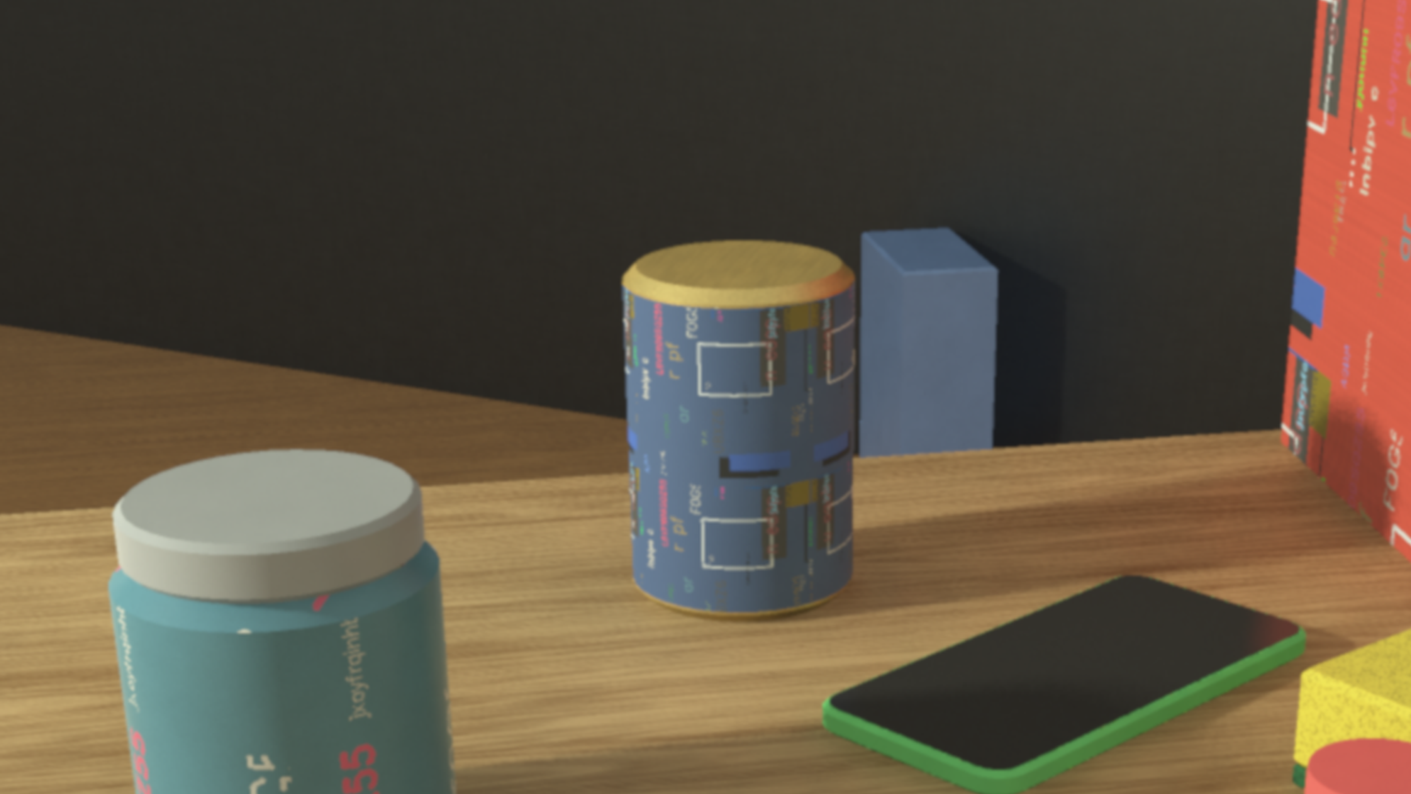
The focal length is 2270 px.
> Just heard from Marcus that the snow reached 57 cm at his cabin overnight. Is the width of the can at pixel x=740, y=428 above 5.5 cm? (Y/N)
Y
